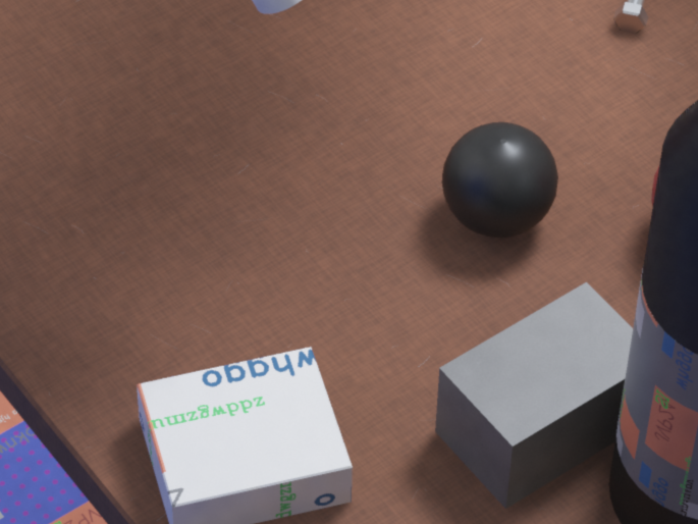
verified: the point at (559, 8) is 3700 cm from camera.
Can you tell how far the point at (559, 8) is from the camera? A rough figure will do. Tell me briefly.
3700 cm can't be right. It looks like about 147 cm.
